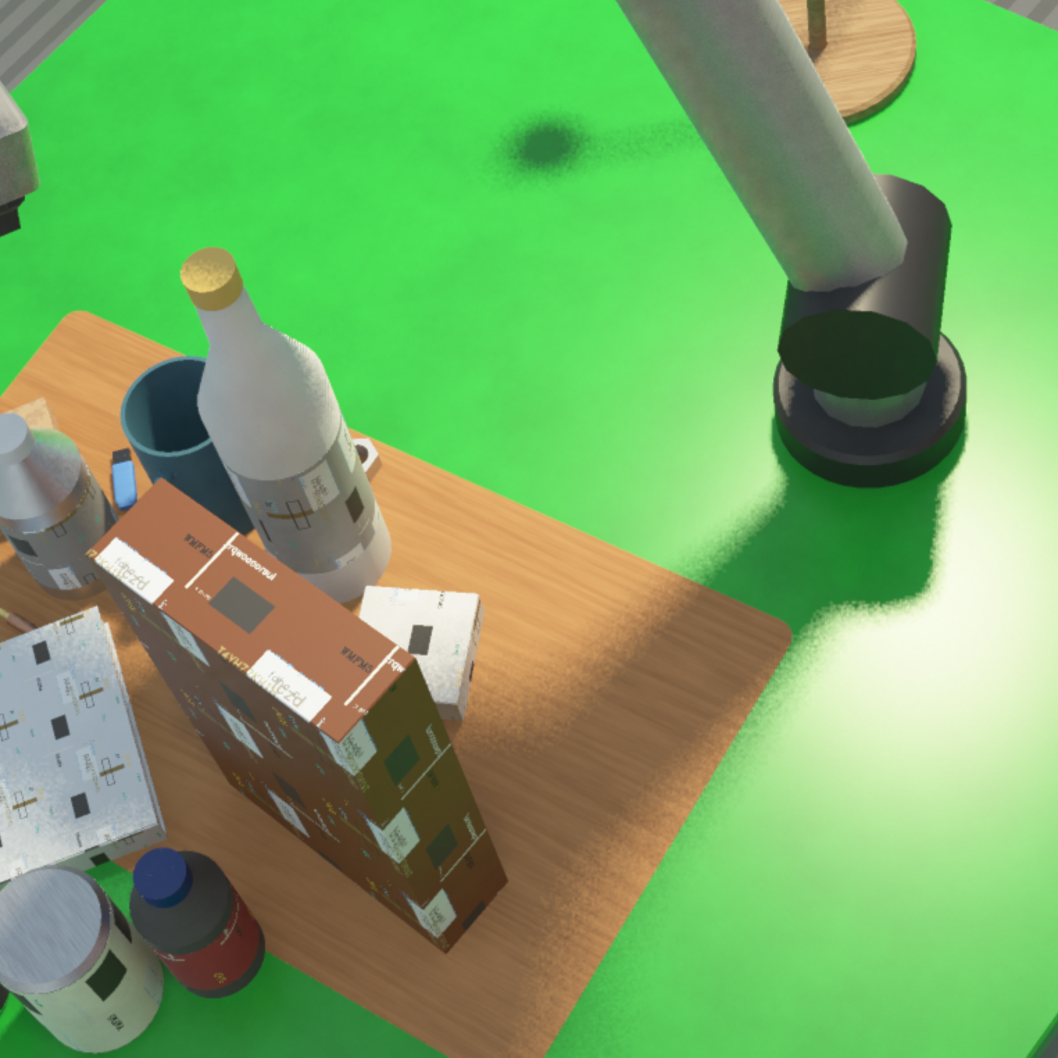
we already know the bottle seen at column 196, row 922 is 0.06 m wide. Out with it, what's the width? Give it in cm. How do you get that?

Physical size = 6.0 cm (your figure)
There's nothing to calculate: the width is 6.0 cm.
